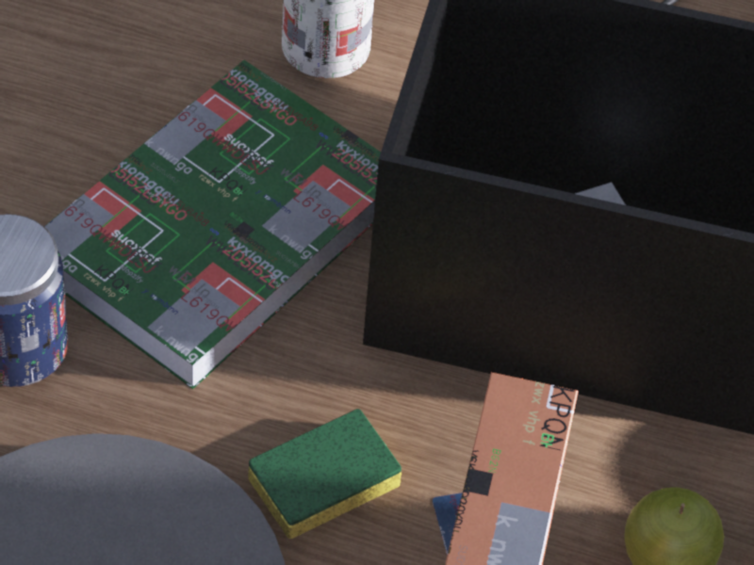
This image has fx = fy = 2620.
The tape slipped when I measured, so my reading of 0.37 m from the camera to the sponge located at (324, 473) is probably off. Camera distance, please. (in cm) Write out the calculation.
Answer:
Real size ≈ 6.5 cm
Edge pixels: (305, 433), (344, 512)
Size in pixels = sqrt((344 - 305)^2 + (512 - 433)^2) = 88 px
Distance from the camera = focal length * real size / size in pixels = 2620 * 6.5 / 88 = 193.5 cm
